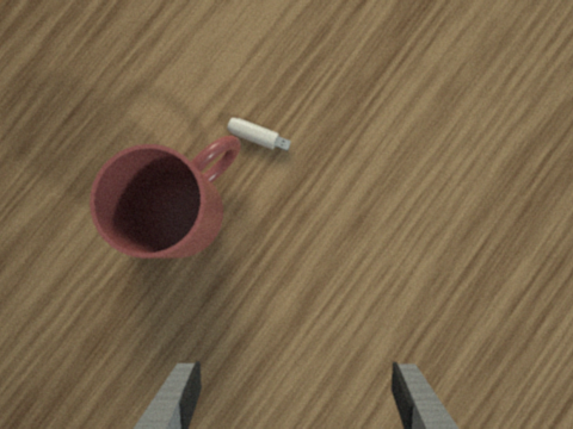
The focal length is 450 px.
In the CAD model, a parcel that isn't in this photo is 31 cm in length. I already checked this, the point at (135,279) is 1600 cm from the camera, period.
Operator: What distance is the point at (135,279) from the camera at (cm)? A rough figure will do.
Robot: About 37 cm, going by the photo. Is 1600 cm a typo?
